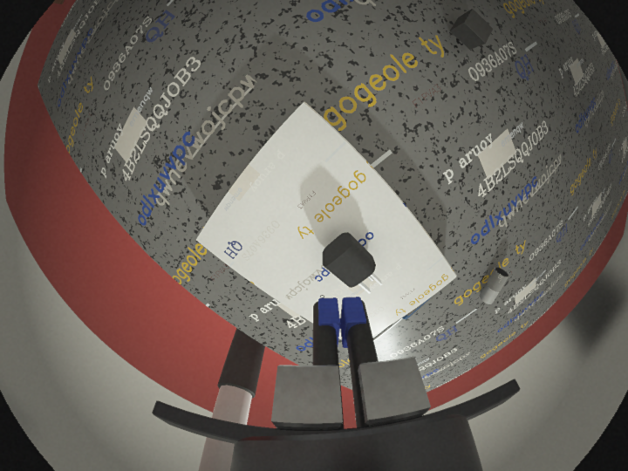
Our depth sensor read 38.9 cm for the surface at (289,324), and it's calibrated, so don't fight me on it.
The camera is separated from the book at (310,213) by 23.5 cm.
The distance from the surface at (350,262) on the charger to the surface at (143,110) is 35.8 cm.
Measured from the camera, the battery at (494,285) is 30.9 cm away.
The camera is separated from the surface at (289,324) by 38.9 cm.
